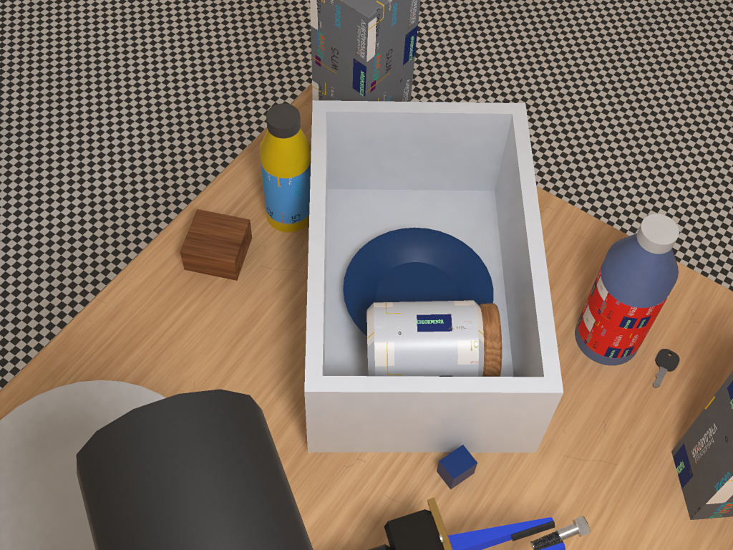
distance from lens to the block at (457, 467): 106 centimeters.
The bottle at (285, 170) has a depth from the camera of 115 centimeters.
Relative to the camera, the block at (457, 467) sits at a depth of 106 centimeters.
